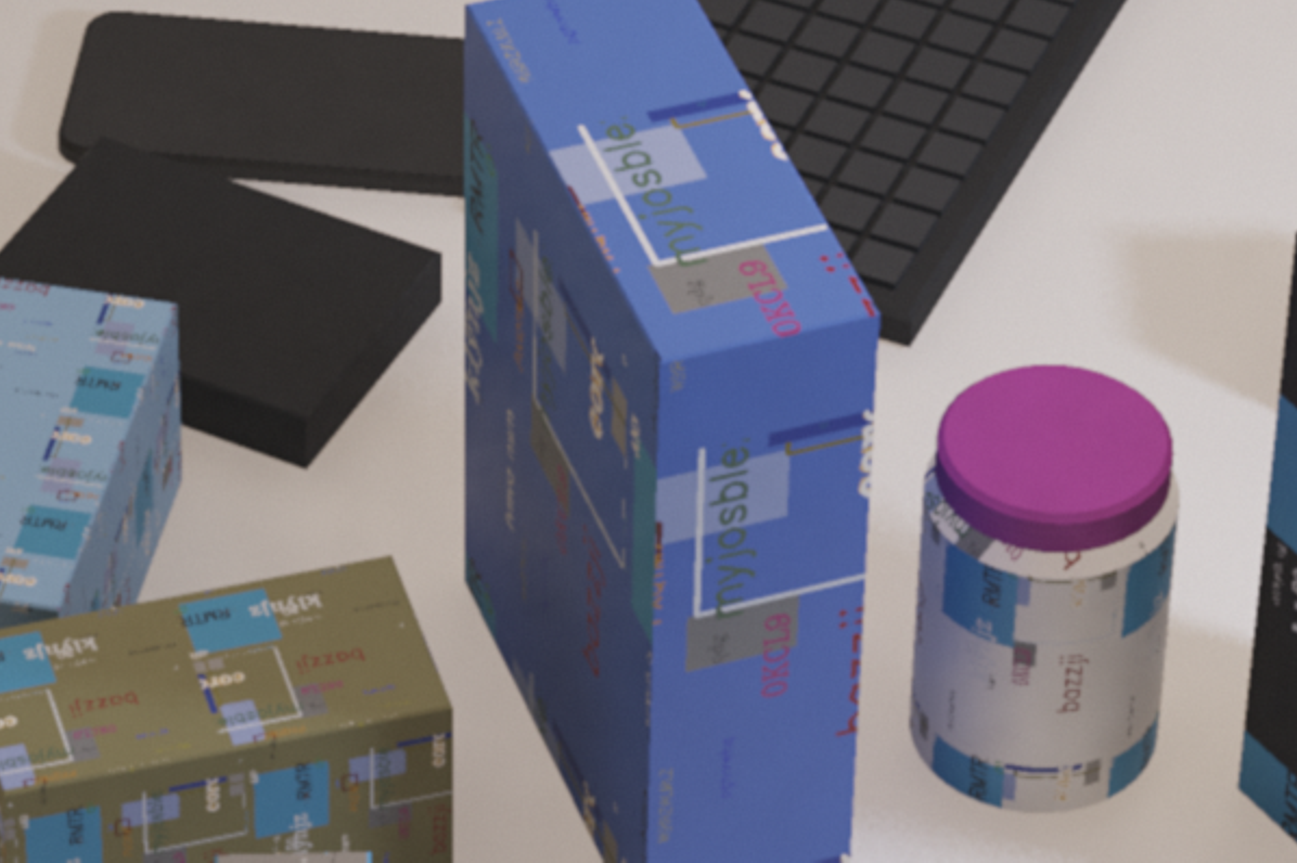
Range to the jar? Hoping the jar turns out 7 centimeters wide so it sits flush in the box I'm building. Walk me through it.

Actual span ≈ 7.0 cm
Edge pixels: (919, 581), (1170, 596)
Apparent span = sqrt((1170 - 919)^2 + (596 - 581)^2) = 251 px
Focal length ≈ 6930 px
Depth = focal length * actual span / apparent span = 6930 * 7.0 / 251 = 193.3 cm
